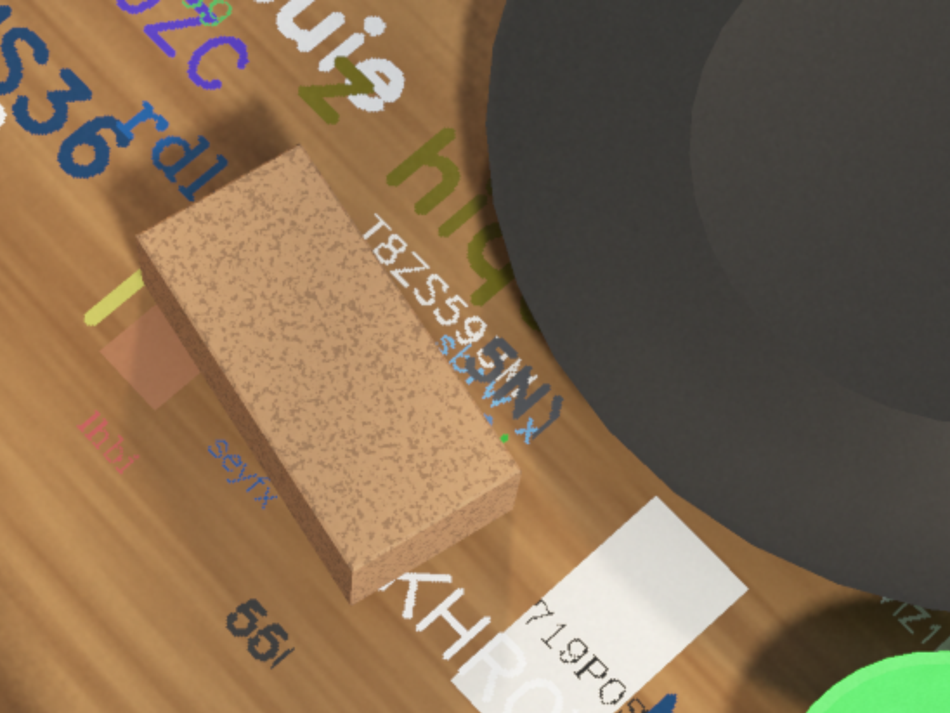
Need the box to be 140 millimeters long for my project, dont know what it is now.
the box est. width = 52 millimeters
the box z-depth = 648 millimeters
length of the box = 106 millimeters
